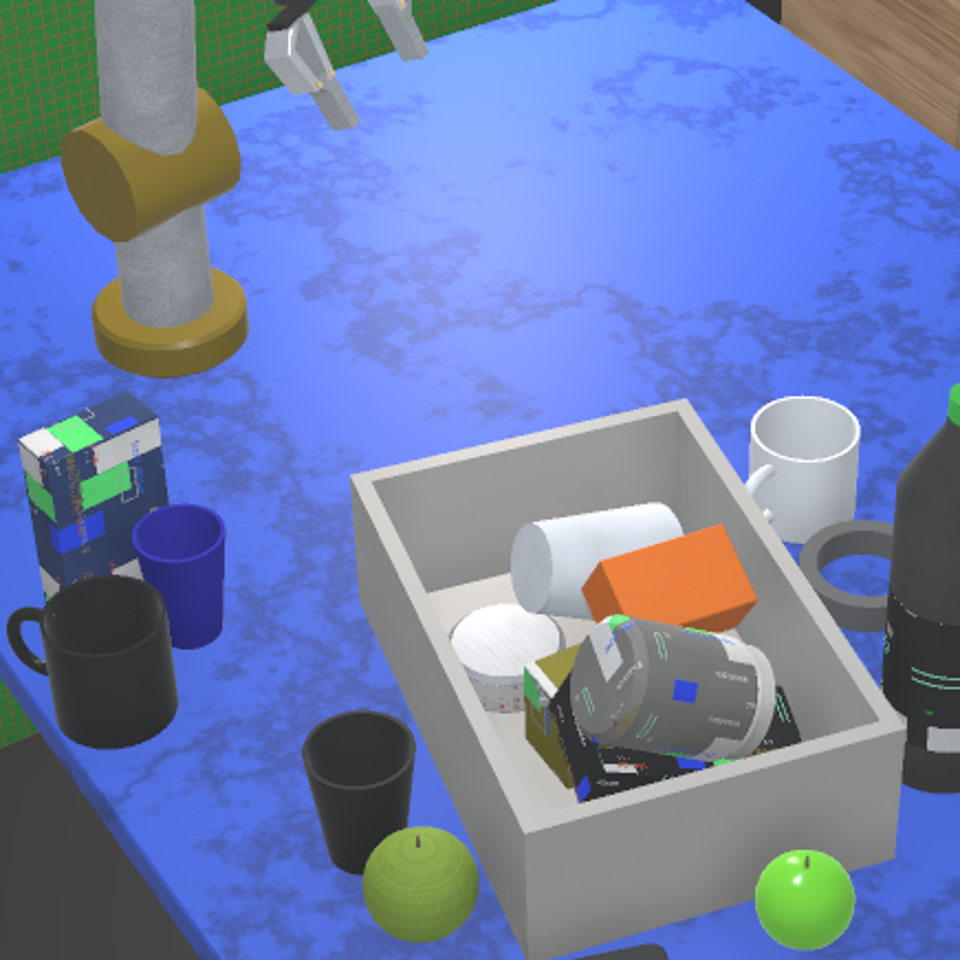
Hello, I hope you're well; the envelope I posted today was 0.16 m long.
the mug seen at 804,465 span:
0.11 m
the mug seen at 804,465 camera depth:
2.06 m
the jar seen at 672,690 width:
0.08 m
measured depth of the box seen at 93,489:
1.94 m
